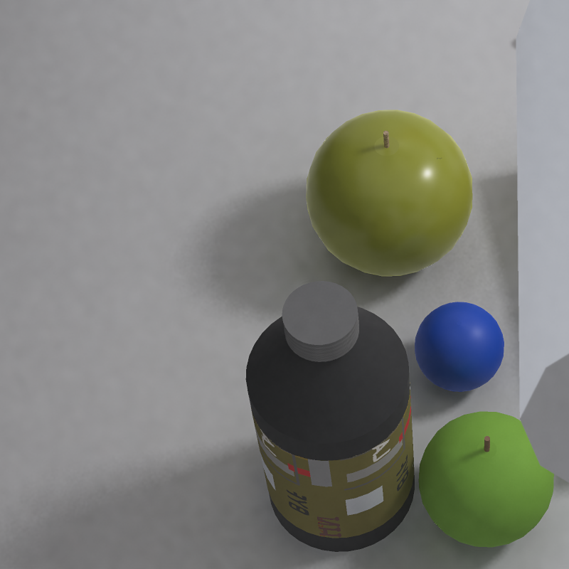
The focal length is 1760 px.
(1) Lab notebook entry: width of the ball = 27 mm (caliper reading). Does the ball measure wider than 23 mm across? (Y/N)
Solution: Y.
